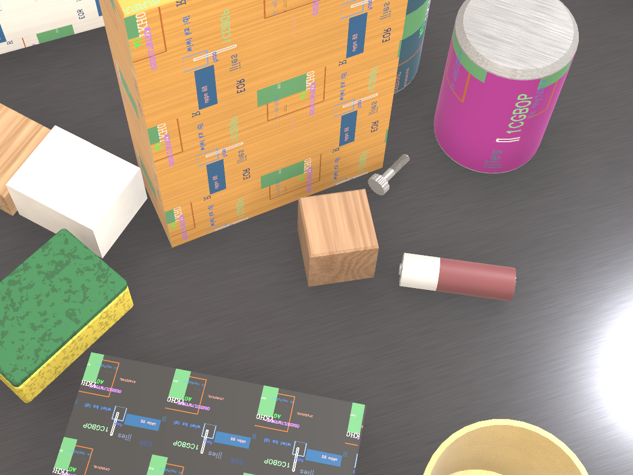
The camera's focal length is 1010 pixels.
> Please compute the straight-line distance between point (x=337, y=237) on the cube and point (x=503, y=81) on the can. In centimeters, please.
13.4
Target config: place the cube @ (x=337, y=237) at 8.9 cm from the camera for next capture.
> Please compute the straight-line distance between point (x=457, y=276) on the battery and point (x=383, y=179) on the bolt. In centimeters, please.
8.5
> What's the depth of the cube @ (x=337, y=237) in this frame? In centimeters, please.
60.5
